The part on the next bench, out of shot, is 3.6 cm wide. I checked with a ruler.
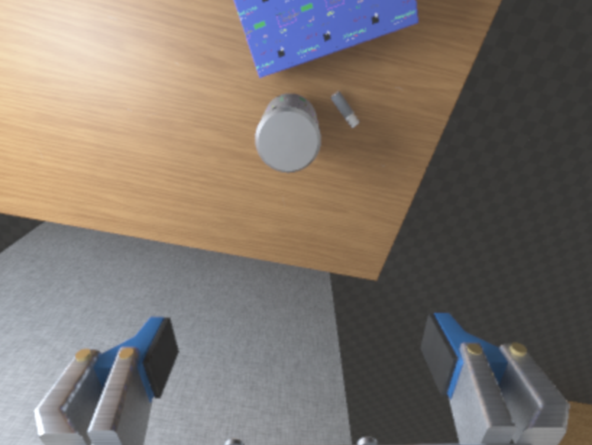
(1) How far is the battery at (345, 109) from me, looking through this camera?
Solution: 43.7 cm
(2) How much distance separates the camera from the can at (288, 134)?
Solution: 35.8 cm
